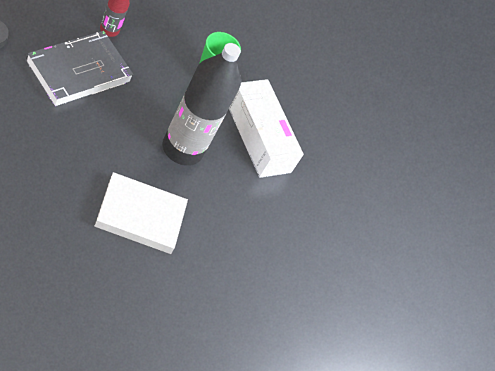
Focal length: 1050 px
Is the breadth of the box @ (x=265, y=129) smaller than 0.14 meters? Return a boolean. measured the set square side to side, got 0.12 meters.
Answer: True
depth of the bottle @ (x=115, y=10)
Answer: 2.18 meters
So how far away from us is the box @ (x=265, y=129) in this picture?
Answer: 2.11 meters
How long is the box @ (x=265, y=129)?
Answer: 0.2 meters
